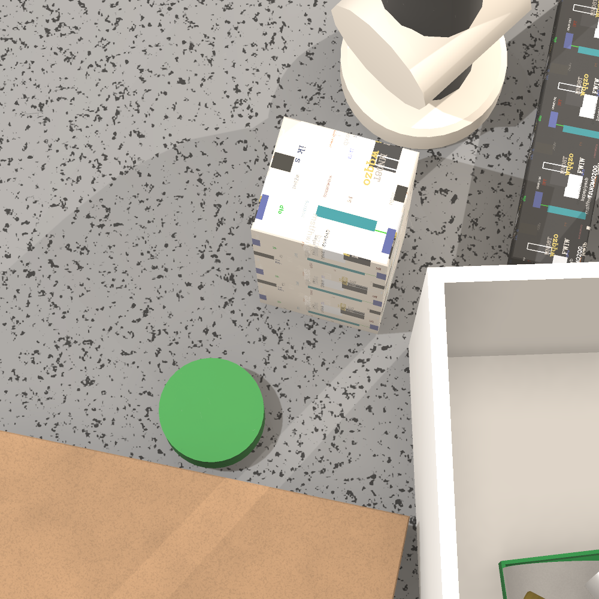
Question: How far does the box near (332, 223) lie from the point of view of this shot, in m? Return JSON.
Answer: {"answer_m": 1.093}

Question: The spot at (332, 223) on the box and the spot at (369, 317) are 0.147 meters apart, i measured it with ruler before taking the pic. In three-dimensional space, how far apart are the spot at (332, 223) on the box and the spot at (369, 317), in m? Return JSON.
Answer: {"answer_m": 0.147}

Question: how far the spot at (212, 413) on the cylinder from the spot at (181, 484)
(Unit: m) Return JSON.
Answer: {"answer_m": 0.052}

